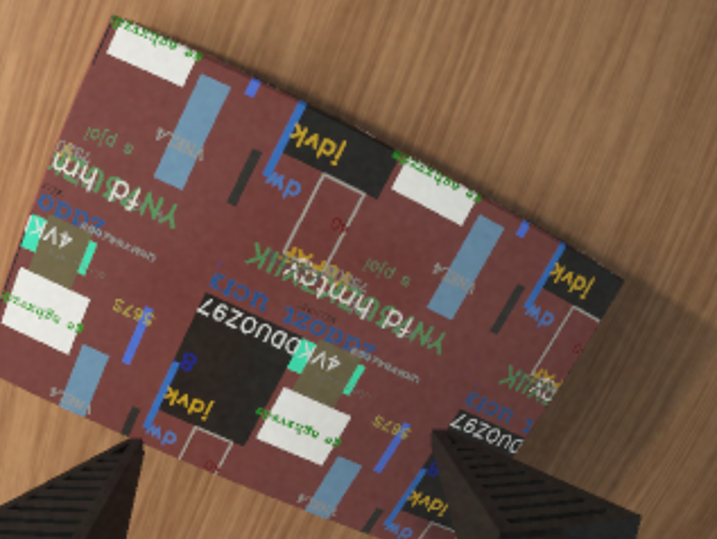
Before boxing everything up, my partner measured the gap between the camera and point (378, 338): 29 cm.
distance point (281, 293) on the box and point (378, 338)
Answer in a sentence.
The segment joining point (281, 293) on the box and point (378, 338) has a length of 4.4 cm.
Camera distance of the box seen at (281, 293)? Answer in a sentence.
Along the camera's viewing axis, the box seen at (281, 293) is 28 cm out.
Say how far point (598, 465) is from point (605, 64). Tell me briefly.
Straight-line distance, point (598, 465) to point (605, 64): 21.4 cm.
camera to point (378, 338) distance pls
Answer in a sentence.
Along the camera's viewing axis, point (378, 338) is 29 cm out.
